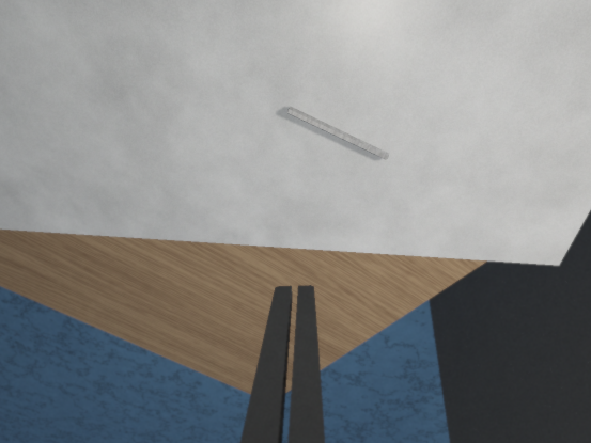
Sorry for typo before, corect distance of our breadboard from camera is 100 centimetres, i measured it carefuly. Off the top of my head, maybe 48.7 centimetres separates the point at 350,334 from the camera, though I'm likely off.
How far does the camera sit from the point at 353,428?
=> 195 centimetres
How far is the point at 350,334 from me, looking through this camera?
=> 33.2 centimetres
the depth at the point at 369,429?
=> 192.7 centimetres
